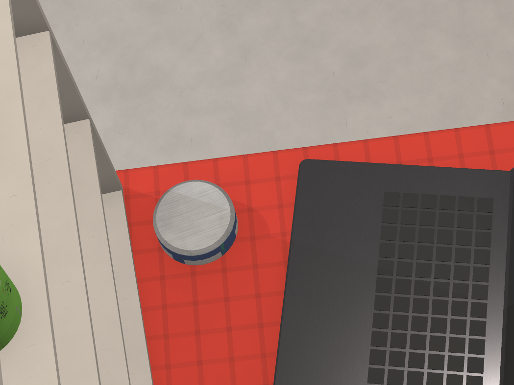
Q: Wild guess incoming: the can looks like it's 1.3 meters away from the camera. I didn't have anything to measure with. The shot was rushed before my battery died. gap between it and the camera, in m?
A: About 1.5 meters
